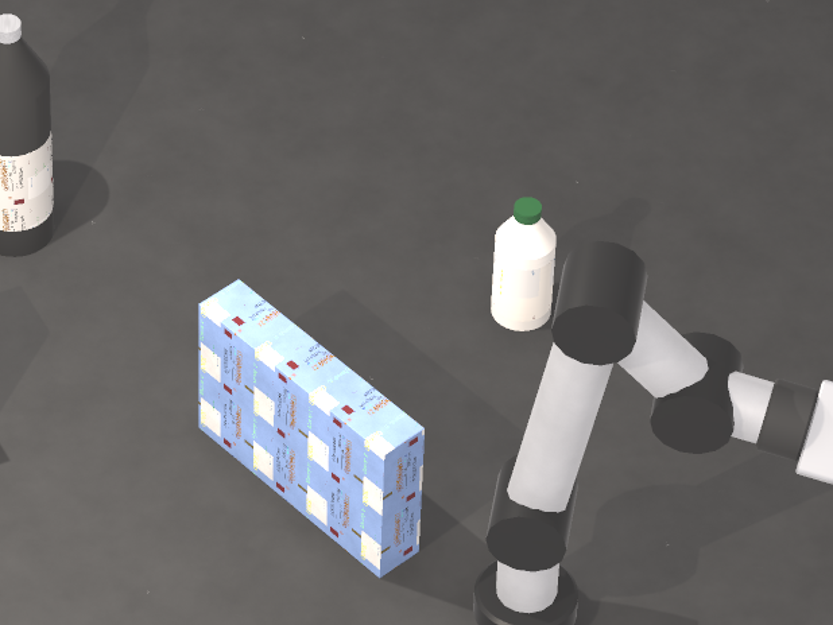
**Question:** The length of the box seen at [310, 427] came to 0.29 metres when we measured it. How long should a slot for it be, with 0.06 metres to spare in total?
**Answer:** Going by the figure you gave, it's 0.35 metres.

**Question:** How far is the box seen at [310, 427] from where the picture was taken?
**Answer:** Seen from the camera, the box seen at [310, 427] lies at a depth of 4.75 metres.

